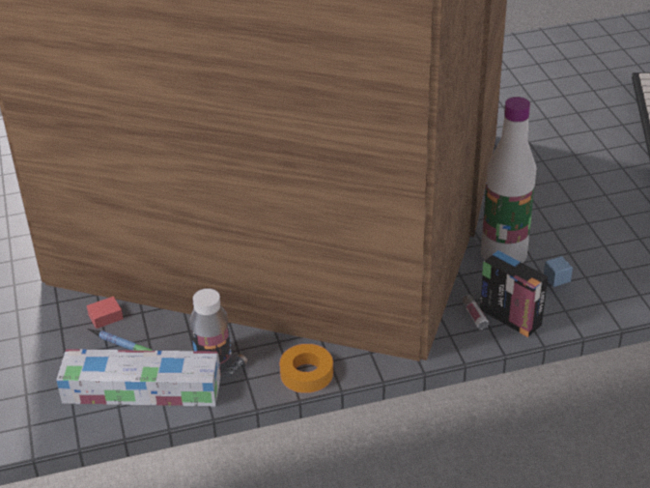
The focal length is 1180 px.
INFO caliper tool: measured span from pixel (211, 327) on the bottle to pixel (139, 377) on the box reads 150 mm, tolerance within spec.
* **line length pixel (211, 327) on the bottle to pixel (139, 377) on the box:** 150 mm
